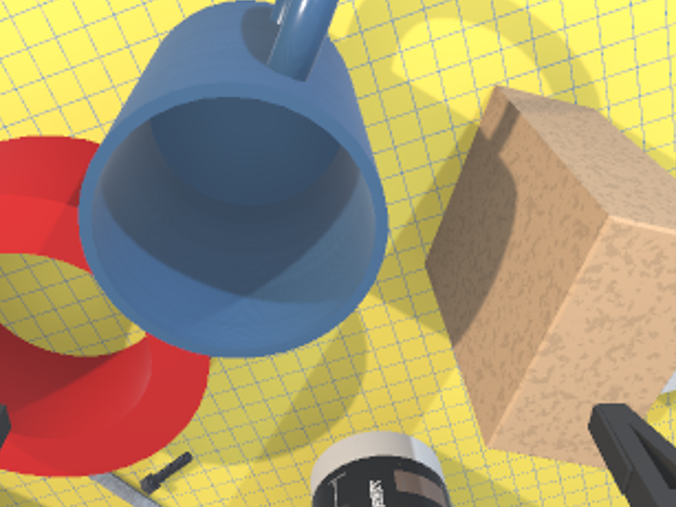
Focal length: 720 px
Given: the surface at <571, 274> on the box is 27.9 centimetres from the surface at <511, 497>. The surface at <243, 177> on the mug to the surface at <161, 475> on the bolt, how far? 20 centimetres
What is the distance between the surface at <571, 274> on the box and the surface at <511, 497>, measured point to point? 27.9 centimetres
